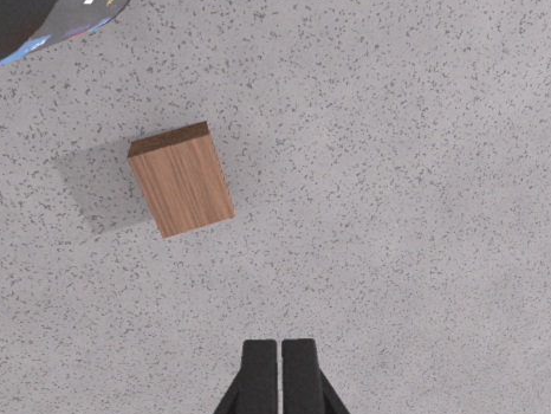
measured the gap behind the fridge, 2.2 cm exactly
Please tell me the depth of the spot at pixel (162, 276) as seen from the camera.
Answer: 22.9 cm.
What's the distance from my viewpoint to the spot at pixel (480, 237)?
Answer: 27.1 cm.
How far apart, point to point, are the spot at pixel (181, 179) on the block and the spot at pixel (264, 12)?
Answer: 8.4 cm.
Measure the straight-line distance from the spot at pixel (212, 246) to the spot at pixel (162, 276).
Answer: 3.4 cm.
